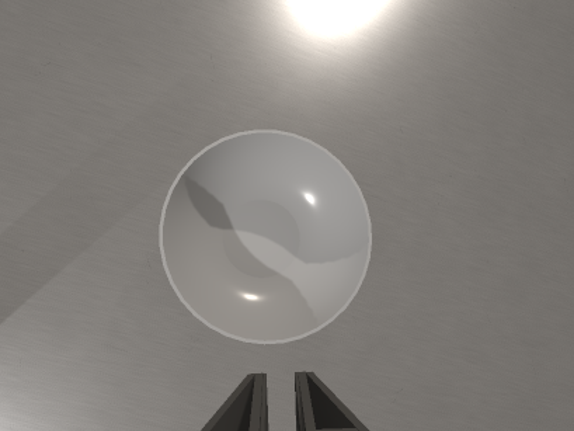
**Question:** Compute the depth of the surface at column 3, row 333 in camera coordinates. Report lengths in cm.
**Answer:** 37.3

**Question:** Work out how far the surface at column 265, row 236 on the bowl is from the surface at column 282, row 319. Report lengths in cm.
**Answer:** 8.7

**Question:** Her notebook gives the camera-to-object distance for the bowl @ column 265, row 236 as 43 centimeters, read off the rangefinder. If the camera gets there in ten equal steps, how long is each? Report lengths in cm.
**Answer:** 4.3

